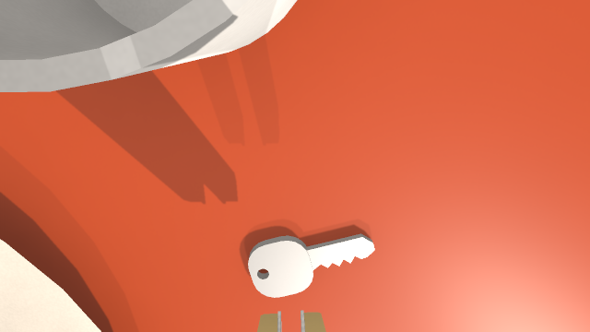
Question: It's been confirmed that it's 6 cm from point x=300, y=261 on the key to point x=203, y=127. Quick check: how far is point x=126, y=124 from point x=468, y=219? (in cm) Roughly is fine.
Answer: about 13 cm

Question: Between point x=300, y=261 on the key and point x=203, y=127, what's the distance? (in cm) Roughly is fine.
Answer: 6 cm

